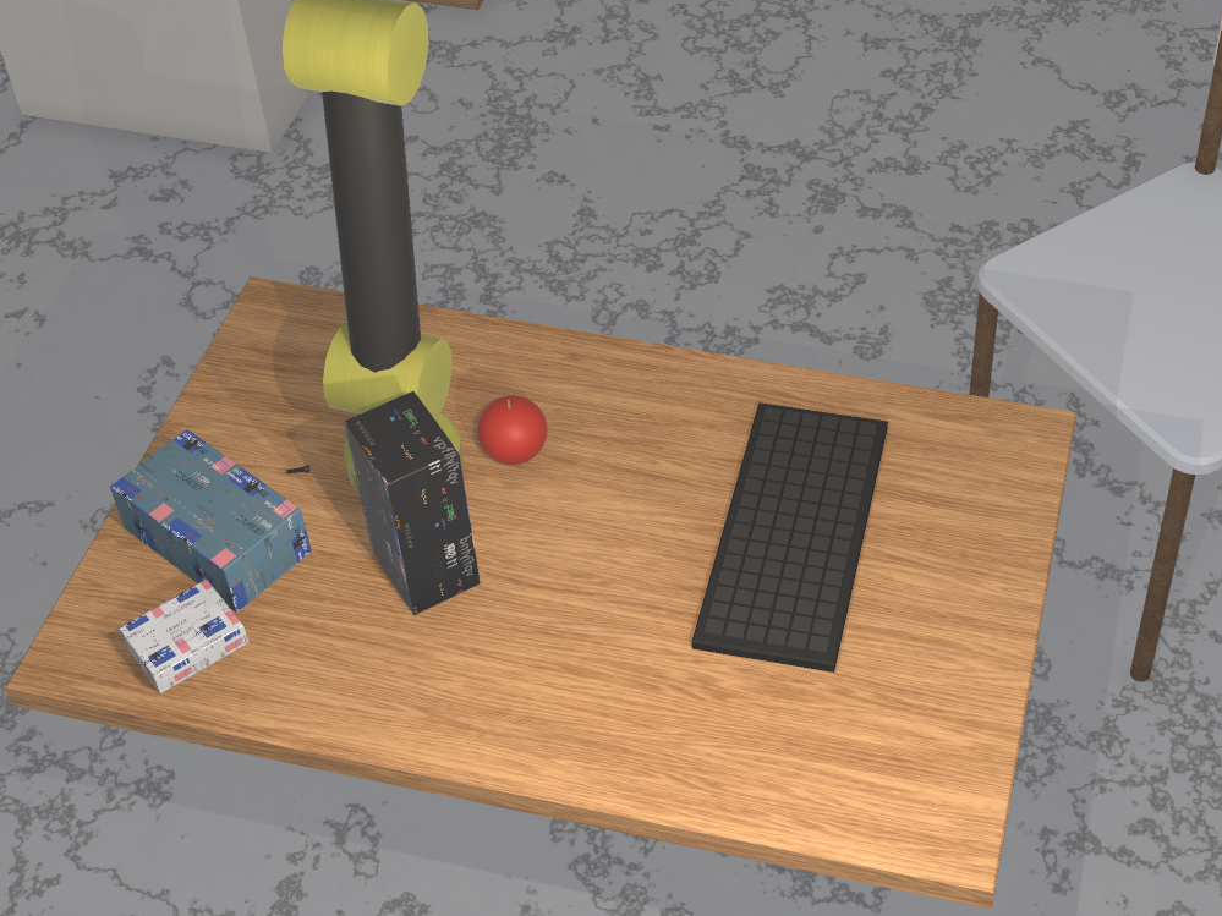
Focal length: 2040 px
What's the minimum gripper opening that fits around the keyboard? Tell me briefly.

I'd estimate 13 centimeters.

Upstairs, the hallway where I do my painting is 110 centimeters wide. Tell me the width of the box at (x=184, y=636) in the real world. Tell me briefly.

About 9 centimeters.

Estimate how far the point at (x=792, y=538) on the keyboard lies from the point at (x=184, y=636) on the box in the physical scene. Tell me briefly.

Straight line: 56 centimeters.

